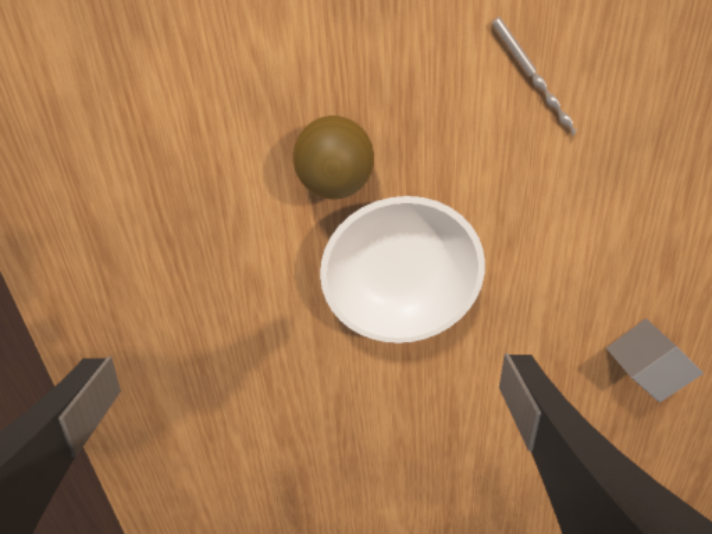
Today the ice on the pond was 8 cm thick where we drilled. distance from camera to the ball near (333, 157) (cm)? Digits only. 17.3
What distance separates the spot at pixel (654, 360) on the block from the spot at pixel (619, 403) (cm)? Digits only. 6
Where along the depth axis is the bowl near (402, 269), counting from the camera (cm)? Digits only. 22.8
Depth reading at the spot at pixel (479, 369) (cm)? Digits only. 26.3
